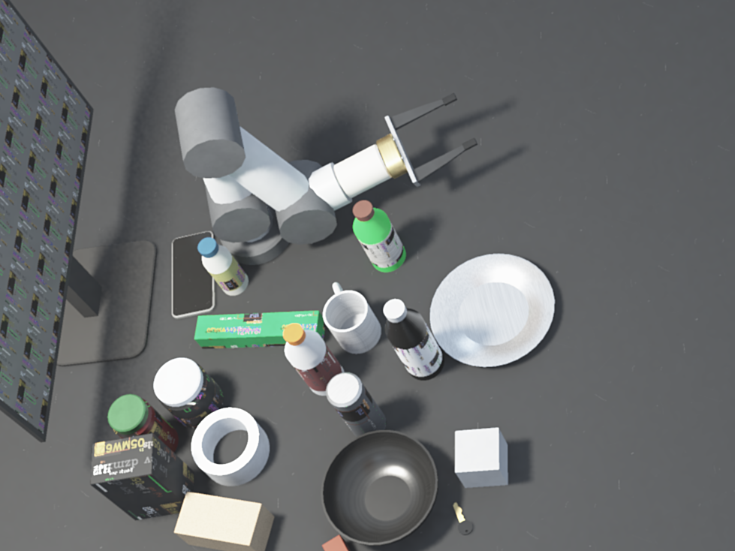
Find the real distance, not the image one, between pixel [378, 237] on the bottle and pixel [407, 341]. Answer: Measured point to point, pixel [378, 237] on the bottle and pixel [407, 341] are 0.2 m apart.
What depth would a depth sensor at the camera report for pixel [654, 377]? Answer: The distance from the camera to pixel [654, 377] is 2.01 m.
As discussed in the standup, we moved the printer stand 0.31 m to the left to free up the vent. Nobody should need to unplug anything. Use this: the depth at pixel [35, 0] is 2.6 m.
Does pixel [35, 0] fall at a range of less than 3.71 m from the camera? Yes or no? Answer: Yes.
